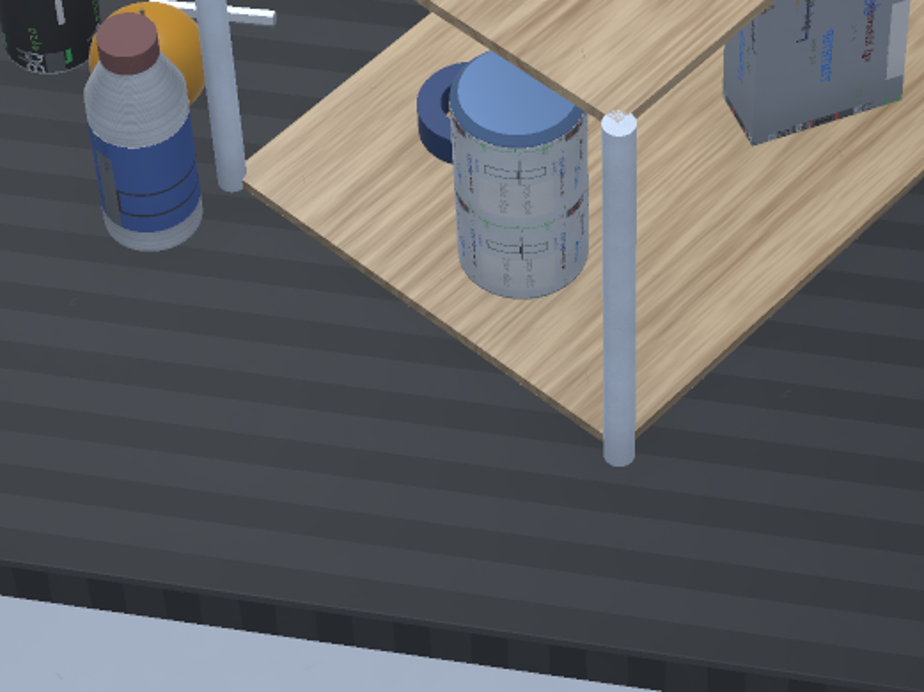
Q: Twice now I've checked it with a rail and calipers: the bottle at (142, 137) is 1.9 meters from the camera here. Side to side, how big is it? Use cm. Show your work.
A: Depth ≈ 190.0 cm (from the question)
Edges: (90, 139), (190, 124)
Span in the image = √((190 - 90)² + (139 - 124)²) = 101 px
Focal length ≈ 3620 px
Actual span = depth × span in the image / focal length = 190.0 × 101 / 3620 = 5.3 cm
